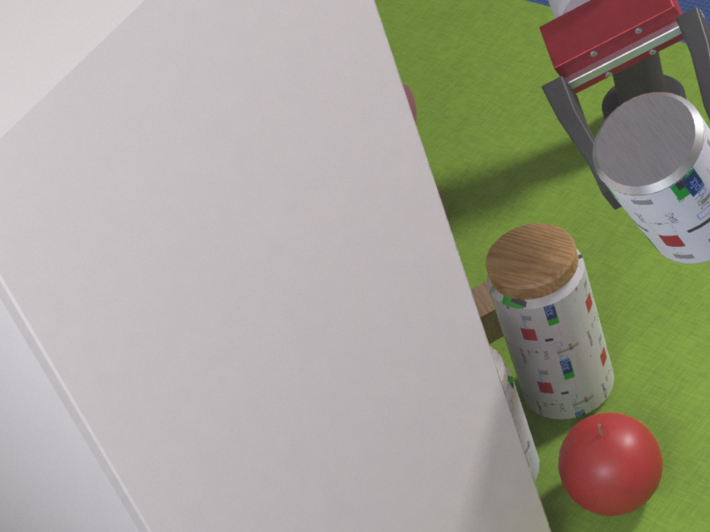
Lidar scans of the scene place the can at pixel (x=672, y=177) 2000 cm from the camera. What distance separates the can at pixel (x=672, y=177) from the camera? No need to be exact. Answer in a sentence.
It looks closer to 110 cm, so I'd double-check that 2000 cm.
